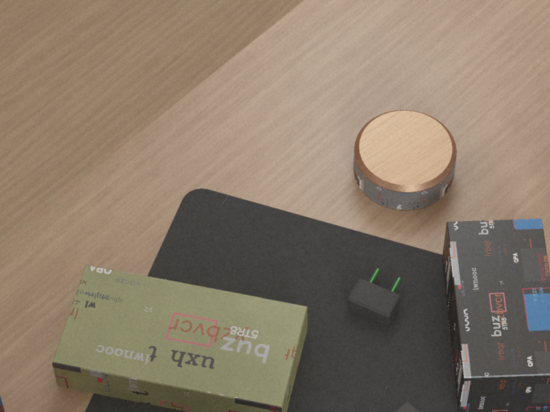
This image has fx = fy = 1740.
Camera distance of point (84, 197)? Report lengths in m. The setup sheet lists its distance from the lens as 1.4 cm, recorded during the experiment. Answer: Roughly 1.45 m. The 1.4 cm figure must have the wrong number or unit.
